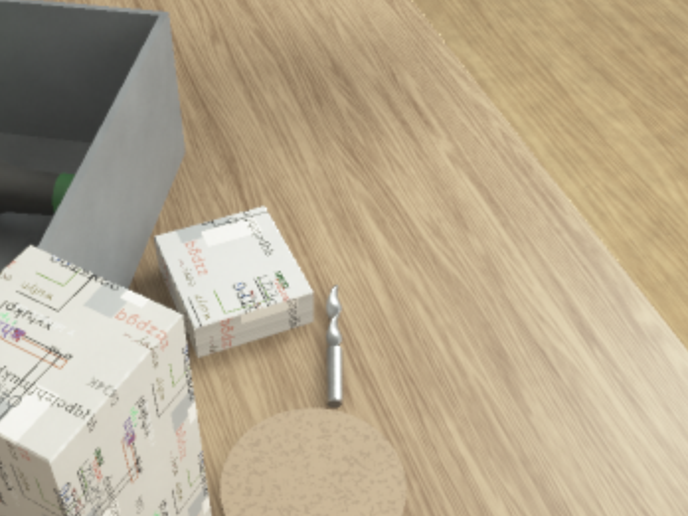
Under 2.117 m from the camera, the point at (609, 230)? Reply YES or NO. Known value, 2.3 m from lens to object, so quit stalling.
NO

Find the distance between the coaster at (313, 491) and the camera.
roughly 0.609 m

